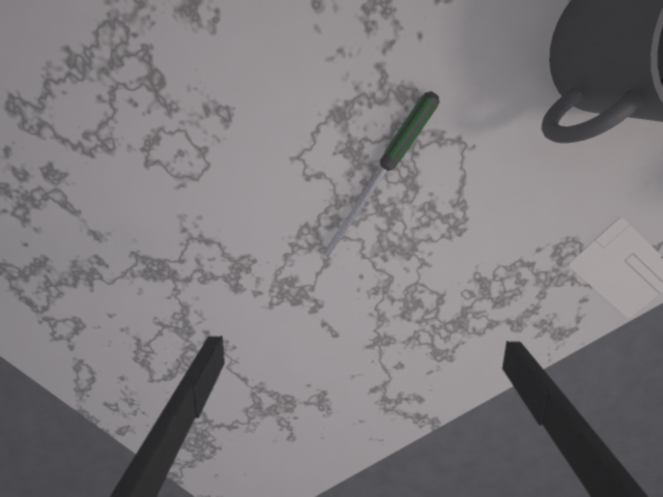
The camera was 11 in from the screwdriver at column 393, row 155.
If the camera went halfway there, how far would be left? 5.5 in
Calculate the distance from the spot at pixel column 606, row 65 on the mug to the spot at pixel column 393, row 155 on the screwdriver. 5 in
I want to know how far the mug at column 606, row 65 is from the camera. 8.6 in
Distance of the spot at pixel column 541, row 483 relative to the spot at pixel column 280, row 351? 67.1 in
